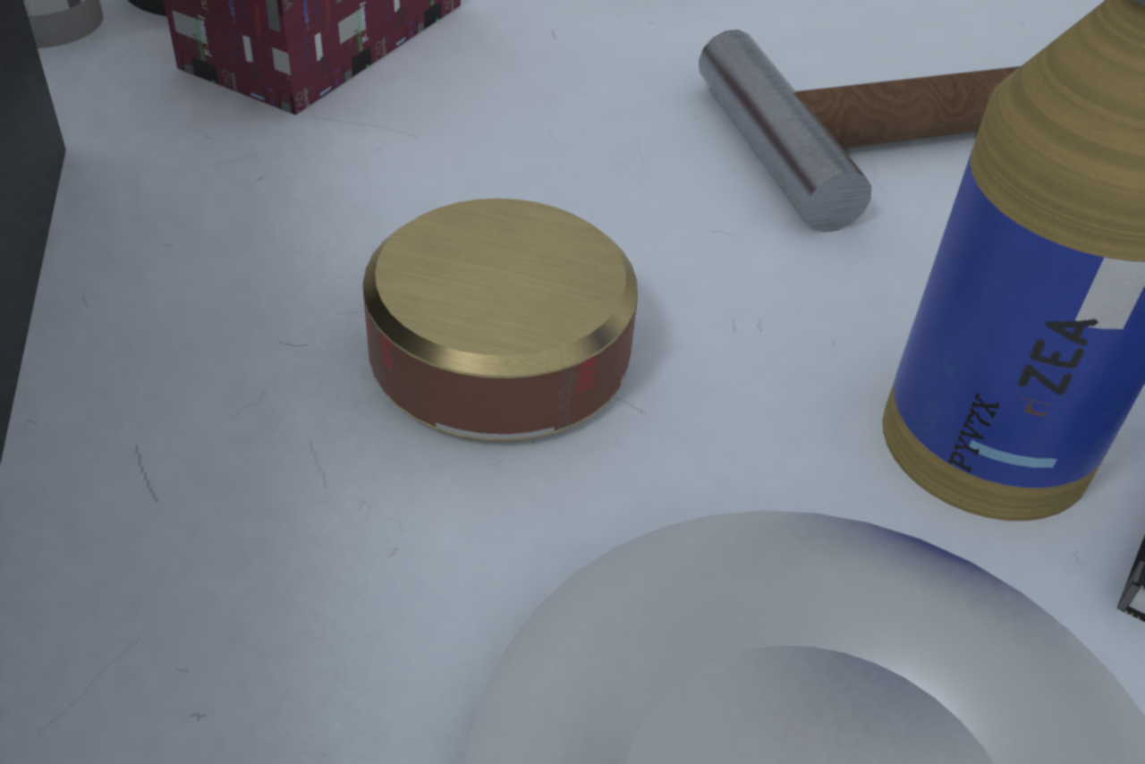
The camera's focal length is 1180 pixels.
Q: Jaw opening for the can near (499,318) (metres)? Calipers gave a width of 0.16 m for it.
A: 0.16 m.
